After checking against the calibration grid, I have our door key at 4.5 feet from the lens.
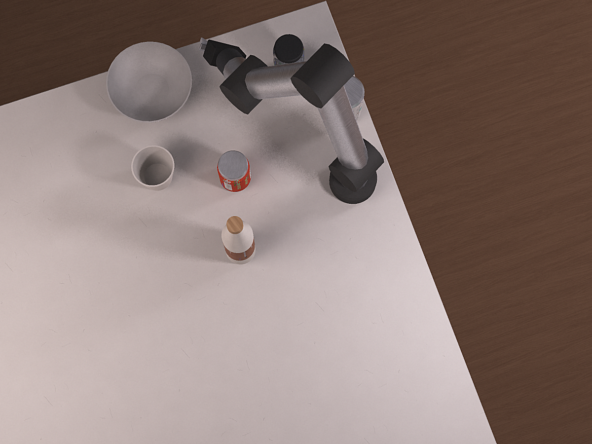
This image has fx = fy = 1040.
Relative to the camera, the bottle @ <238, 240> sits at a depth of 6.4 feet.
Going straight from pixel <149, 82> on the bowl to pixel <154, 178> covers 0.7 feet.
